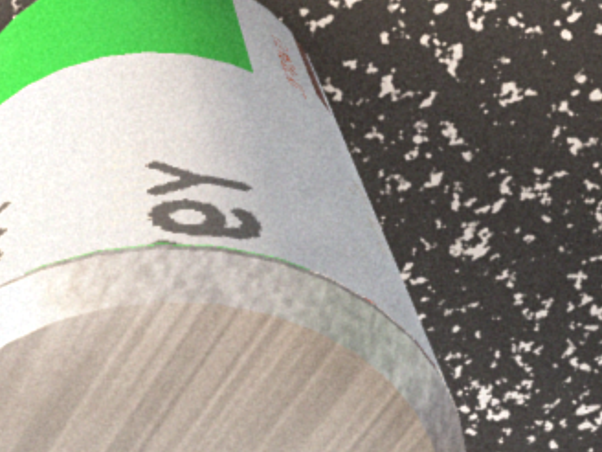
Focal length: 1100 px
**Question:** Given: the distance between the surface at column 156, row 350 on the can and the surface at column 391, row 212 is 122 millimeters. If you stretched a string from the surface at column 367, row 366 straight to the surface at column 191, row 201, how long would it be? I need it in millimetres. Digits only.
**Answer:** 25

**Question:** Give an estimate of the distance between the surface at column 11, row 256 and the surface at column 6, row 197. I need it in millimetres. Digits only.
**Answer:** 15

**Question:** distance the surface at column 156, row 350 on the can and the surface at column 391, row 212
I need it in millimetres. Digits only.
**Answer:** 122

